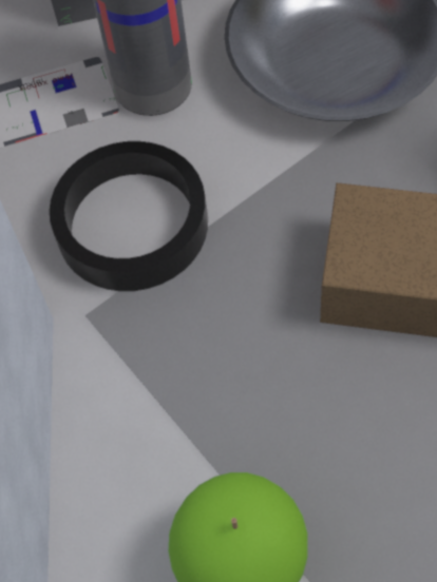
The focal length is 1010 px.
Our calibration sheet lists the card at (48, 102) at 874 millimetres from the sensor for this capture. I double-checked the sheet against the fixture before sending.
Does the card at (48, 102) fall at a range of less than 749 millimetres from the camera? No
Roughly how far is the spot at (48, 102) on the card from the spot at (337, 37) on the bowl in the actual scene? 263 millimetres
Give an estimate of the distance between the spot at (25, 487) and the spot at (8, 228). 162 millimetres
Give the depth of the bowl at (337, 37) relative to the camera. 882 millimetres
